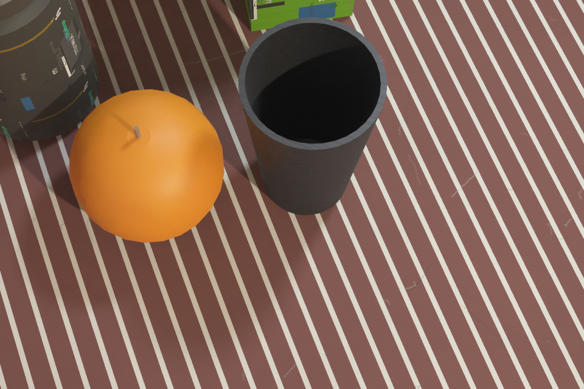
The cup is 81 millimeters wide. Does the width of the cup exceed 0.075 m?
Yes.
